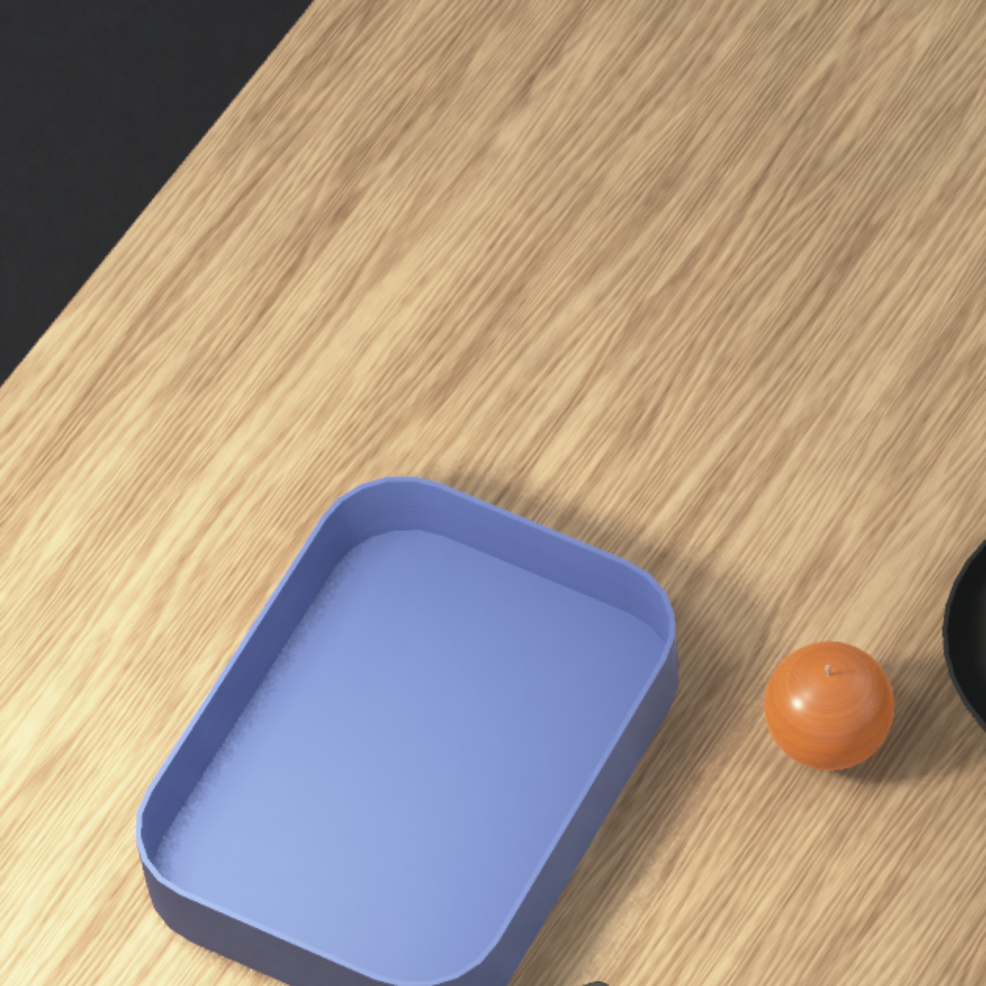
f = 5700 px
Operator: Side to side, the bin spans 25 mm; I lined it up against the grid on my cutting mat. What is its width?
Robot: It looks closer to 25 cm, so I'd double-check that 25 mm.
